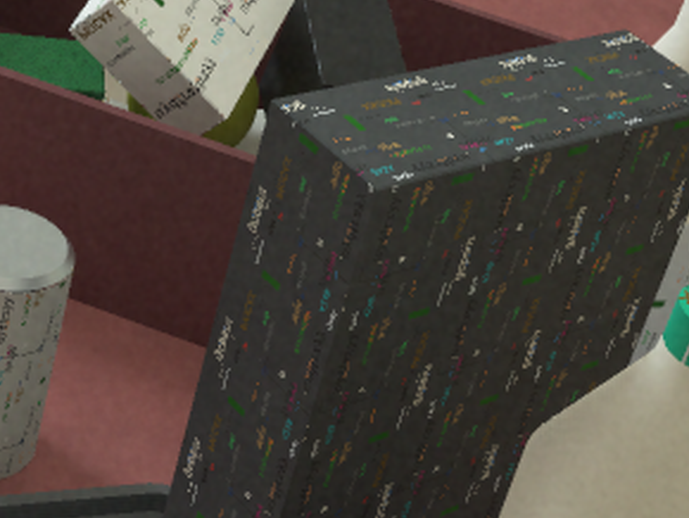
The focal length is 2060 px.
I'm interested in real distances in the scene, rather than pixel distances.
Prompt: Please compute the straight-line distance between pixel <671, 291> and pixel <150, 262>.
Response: Just about 273 mm.

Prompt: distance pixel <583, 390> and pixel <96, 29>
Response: Roughly 365 mm in a straight line.

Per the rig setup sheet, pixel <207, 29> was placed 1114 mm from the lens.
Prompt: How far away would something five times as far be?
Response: It works out to 5570 mm.

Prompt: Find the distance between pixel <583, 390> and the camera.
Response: 858 mm from the camera.

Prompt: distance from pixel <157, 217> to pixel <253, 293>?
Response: 342 mm

